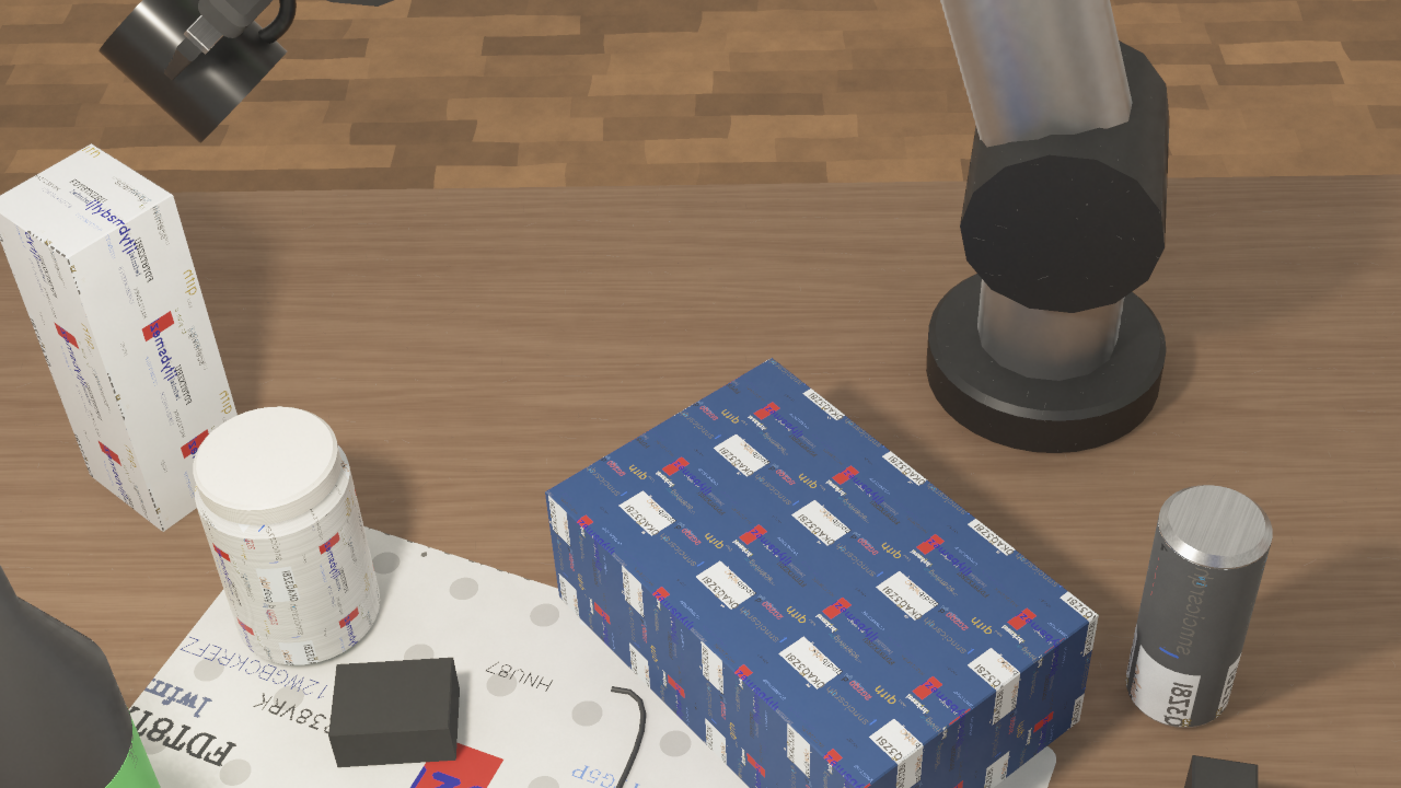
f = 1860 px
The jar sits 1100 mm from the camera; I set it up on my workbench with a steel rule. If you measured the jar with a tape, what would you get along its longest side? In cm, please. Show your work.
Distance from the camera = 110.0 cm (given)
Endpoints: (253, 409), (316, 661)
Apparent size = √((316 − 253)² + (661 − 409)²) = 260 px
True size = distance from the camera × apparent size / focal length = 110.0 × 260 / 1860 = 15.4 cm
